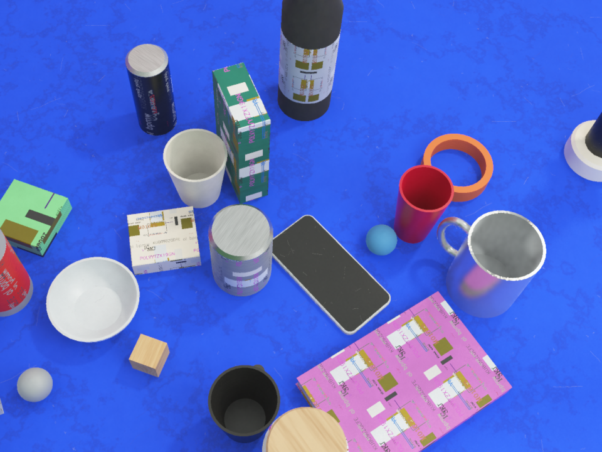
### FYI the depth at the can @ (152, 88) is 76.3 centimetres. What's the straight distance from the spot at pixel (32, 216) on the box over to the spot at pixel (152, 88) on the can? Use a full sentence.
The spot at pixel (32, 216) on the box and the spot at pixel (152, 88) on the can are 17.4 centimetres apart.

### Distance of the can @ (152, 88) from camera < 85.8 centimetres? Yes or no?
yes

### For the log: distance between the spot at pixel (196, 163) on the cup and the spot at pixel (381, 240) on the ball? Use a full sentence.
The 3D distance between the spot at pixel (196, 163) on the cup and the spot at pixel (381, 240) on the ball comes to 21 centimetres.

